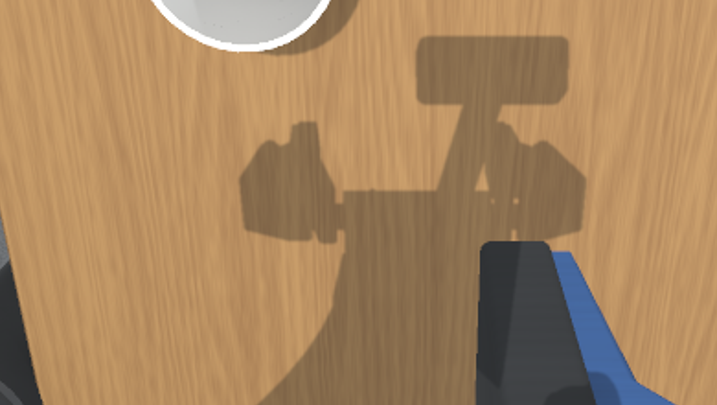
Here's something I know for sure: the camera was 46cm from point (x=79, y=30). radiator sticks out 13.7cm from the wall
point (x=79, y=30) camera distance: 46cm
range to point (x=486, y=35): 44cm
